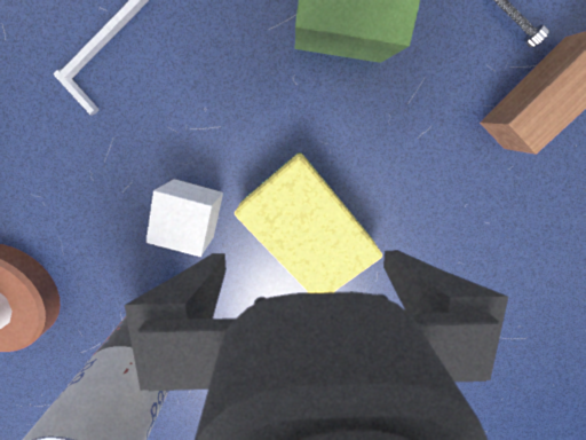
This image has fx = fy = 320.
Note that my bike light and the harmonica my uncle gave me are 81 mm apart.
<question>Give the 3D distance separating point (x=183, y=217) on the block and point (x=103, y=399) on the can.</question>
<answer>105 mm</answer>
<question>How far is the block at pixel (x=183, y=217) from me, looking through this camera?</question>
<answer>206 mm</answer>
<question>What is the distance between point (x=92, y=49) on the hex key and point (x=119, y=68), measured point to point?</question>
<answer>17 mm</answer>
